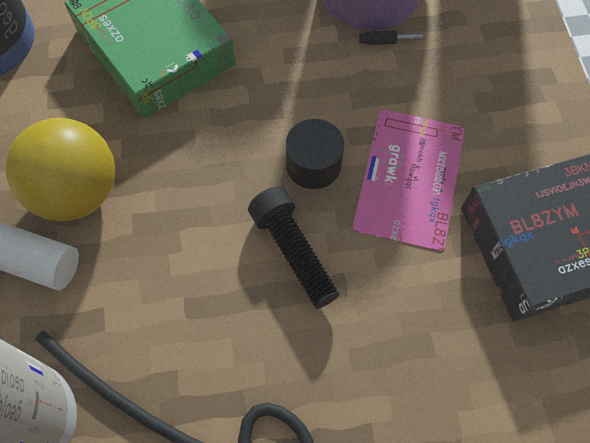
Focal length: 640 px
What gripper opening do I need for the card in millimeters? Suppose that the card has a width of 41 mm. 41 mm wide.
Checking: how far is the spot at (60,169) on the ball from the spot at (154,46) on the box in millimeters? 82 mm
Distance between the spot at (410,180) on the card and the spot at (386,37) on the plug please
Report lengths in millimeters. I get 78 mm.
